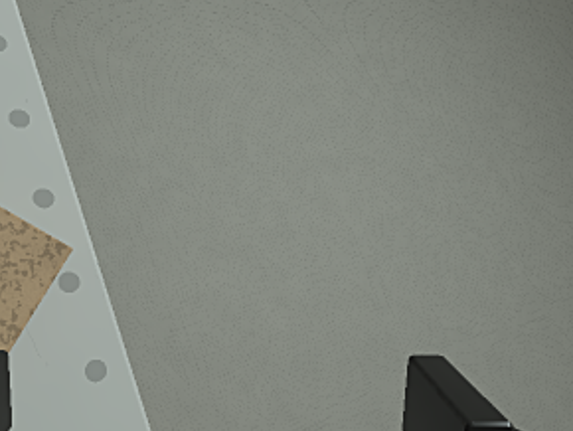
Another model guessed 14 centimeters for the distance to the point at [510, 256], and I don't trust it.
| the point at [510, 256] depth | 179.3 centimeters. |
